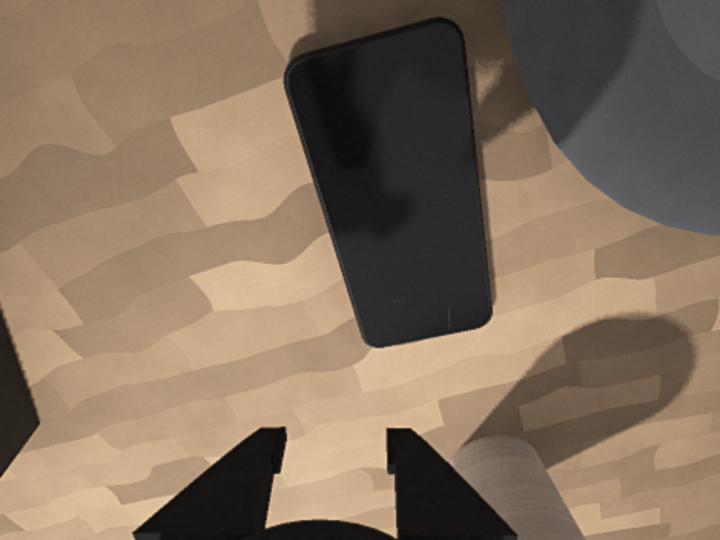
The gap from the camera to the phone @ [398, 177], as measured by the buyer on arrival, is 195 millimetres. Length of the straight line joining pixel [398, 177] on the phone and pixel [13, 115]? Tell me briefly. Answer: 155 millimetres
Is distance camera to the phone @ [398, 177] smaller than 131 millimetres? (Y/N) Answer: N
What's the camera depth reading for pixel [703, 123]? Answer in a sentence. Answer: The camera is 185 millimetres from pixel [703, 123].
